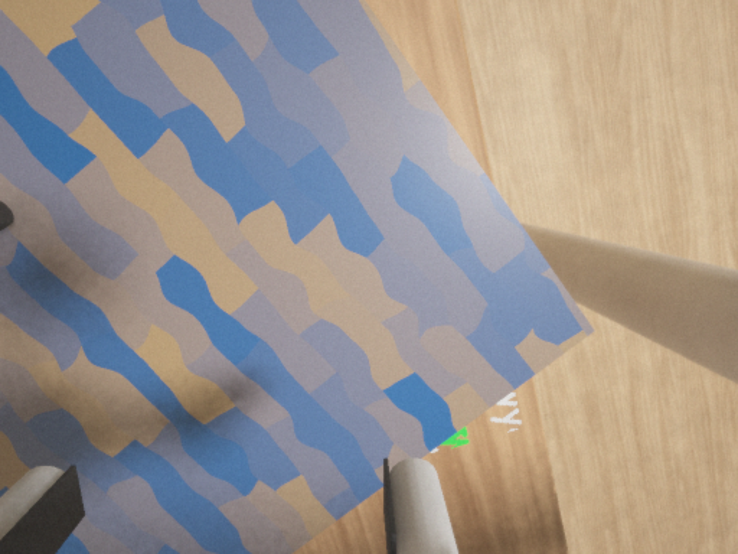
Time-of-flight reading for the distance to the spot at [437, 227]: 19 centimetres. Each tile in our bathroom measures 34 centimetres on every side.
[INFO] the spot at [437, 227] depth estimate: 19 centimetres
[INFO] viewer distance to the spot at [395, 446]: 21 centimetres
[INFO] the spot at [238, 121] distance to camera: 18 centimetres
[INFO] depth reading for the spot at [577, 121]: 84 centimetres
